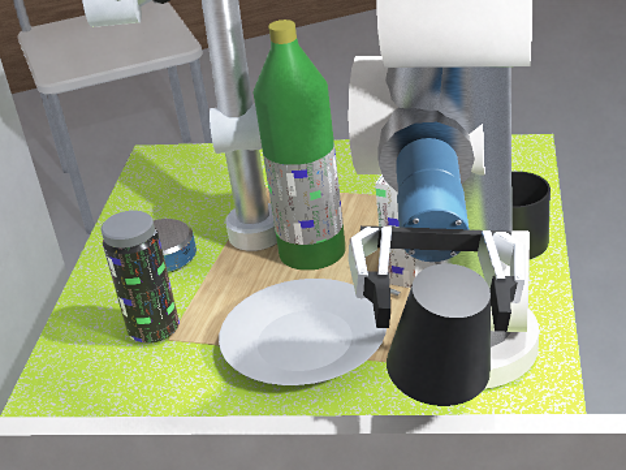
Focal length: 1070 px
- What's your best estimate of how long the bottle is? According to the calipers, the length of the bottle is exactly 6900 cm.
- Roughly 31.6 cm. The 6900 cm figure must have the wrong number or unit.
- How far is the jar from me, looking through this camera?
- about 120.7 cm
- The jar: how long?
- about 15.8 cm
